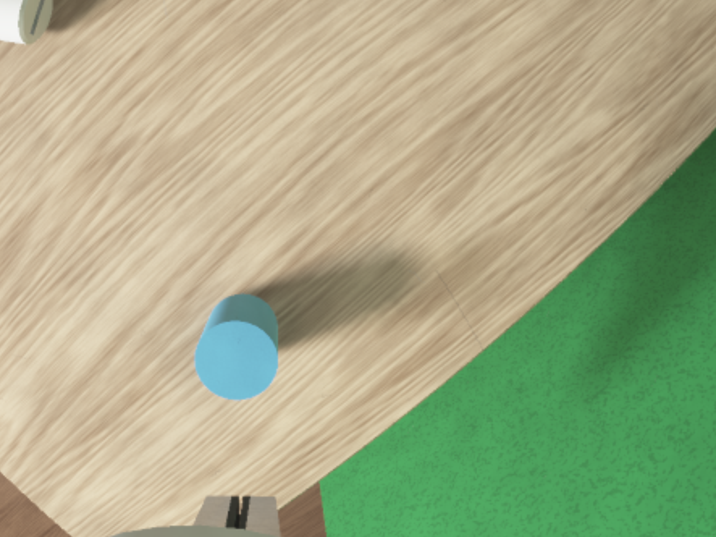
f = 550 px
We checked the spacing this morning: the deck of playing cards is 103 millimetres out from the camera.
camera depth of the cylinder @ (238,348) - 205 millimetres
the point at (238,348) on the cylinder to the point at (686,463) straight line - 367 millimetres
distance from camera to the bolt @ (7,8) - 179 millimetres
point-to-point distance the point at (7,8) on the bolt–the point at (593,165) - 283 millimetres
